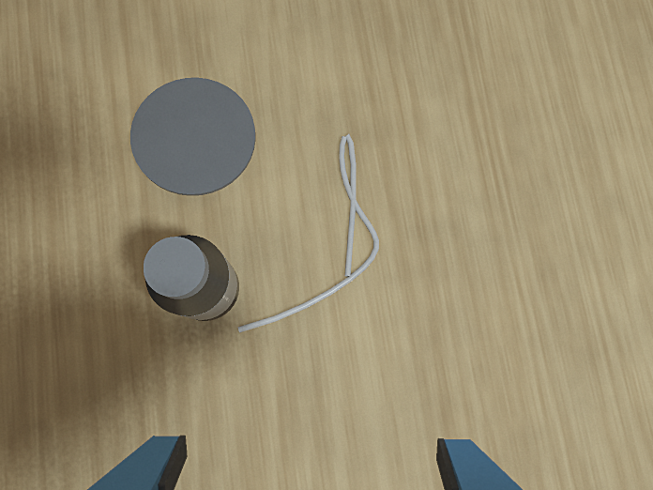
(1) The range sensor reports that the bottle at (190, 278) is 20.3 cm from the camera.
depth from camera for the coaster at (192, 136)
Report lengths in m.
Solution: about 0.288m
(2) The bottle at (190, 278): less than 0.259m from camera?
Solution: yes
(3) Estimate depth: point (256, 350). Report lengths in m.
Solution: about 0.272m
